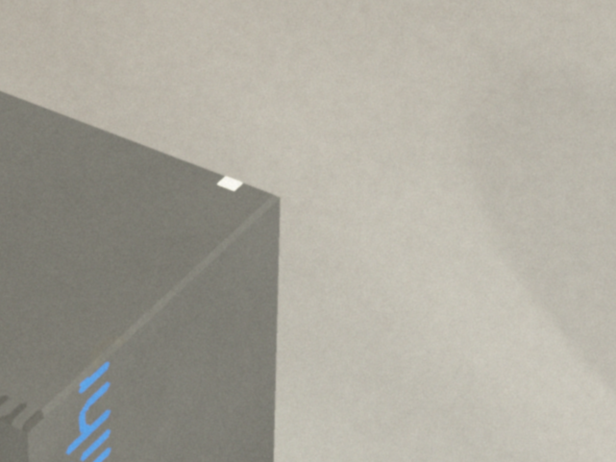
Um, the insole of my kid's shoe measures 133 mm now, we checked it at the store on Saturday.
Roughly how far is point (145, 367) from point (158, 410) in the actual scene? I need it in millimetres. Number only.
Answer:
11
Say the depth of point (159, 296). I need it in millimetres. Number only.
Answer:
476
